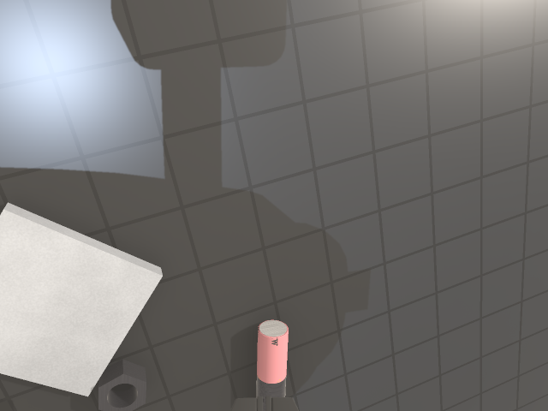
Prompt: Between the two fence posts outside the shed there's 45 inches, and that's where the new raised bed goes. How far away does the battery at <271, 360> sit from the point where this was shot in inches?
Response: Close to 8.2 inches.

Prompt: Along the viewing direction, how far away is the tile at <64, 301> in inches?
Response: Roughly 6.9 inches from the viewpoint.

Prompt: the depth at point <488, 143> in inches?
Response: Depth: 8.9 inches.

